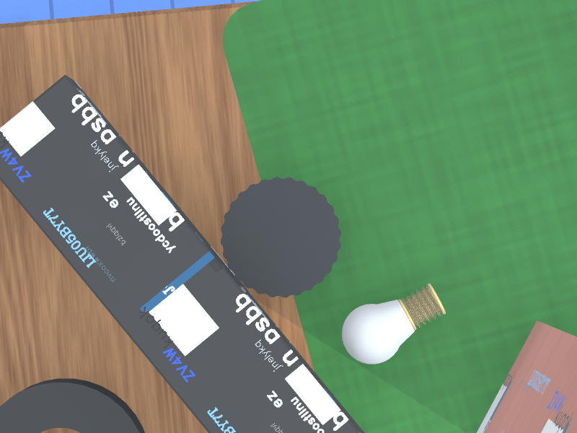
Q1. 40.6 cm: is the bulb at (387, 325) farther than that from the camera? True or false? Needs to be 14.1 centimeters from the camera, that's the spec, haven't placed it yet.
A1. True

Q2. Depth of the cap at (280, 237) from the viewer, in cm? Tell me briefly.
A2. The depth of the cap at (280, 237) is 75.5 cm.

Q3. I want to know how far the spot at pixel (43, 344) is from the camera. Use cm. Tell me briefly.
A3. The distance from the camera to the spot at pixel (43, 344) is 77.4 cm.

